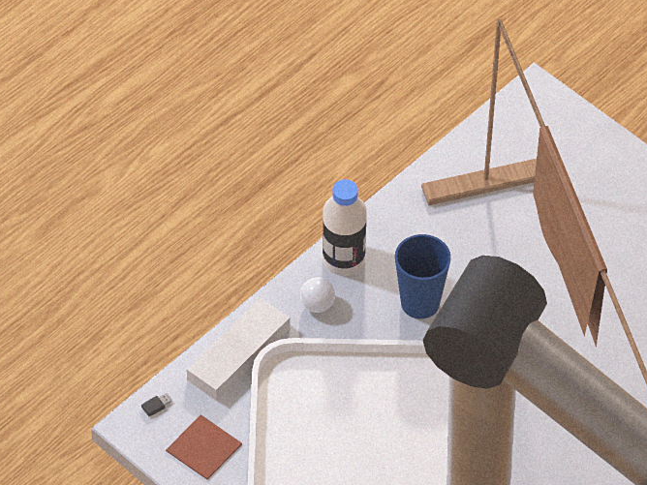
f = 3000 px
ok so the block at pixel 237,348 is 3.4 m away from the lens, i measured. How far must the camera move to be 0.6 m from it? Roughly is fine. 2.8 m
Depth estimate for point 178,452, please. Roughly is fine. about 3.3 m
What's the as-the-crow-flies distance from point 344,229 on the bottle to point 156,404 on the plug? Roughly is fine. about 0.3 m
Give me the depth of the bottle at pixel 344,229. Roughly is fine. about 3.4 m
